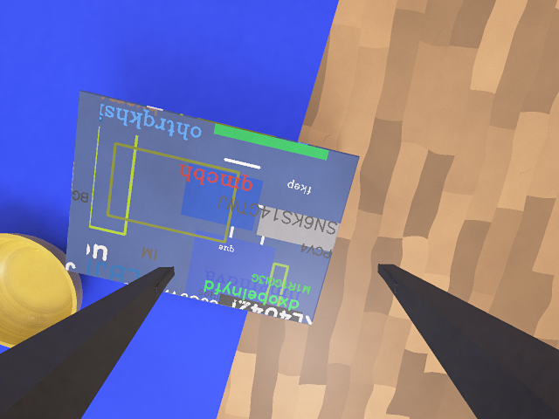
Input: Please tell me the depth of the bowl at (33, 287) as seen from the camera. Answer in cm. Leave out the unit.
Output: 22.2
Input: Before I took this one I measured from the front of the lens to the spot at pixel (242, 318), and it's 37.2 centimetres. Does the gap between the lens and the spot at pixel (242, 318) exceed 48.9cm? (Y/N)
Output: N
